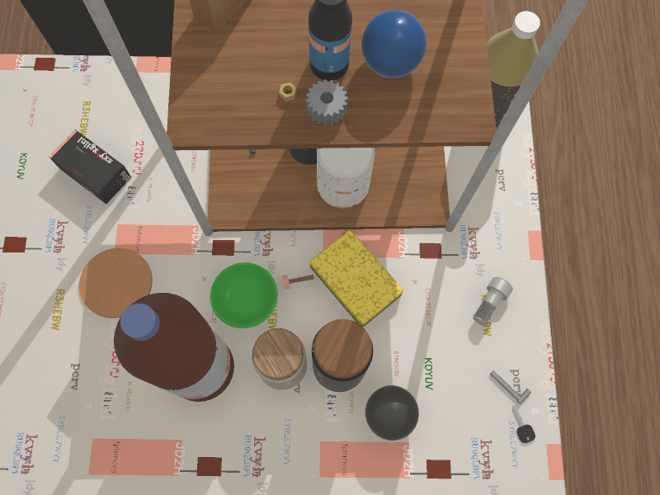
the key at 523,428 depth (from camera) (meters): 0.839
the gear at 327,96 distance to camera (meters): 0.673
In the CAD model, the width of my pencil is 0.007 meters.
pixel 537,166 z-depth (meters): 1.816
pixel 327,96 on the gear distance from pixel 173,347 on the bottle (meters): 0.294
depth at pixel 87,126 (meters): 0.965
